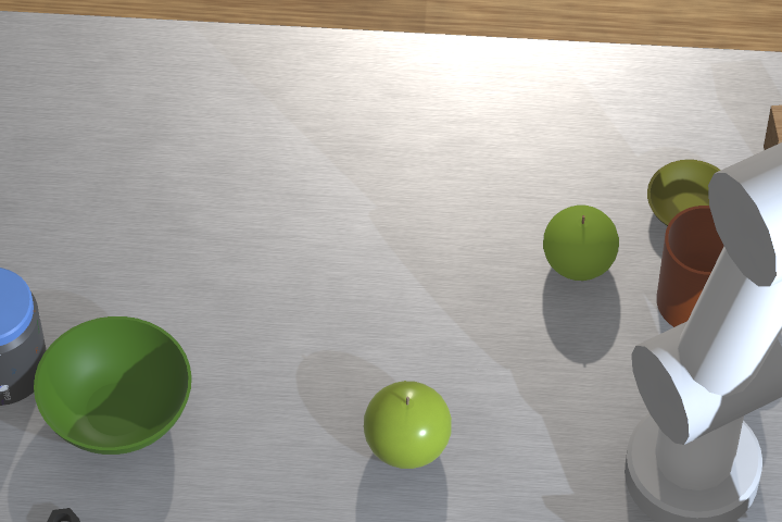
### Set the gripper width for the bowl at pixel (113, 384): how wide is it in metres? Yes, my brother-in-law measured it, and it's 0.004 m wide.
About 0.14 m, going by the photo. Is 0.004 m a typo?

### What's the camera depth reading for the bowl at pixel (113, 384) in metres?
2.49 m

